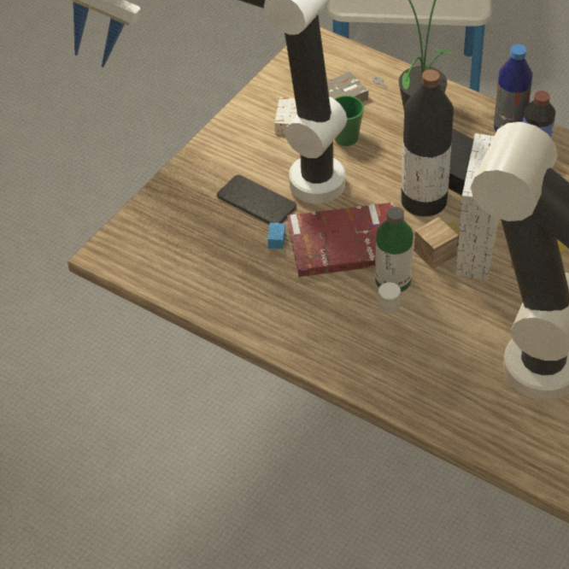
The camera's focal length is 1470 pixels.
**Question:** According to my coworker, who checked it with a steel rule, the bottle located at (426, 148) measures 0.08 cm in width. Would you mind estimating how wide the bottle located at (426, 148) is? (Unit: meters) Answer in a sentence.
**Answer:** I think there's been a mix-up: it looks like 0.08 m, not 0.08 cm.

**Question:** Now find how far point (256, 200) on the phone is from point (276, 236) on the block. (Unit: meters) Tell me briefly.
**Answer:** Roughly 0.12 m in a straight line.

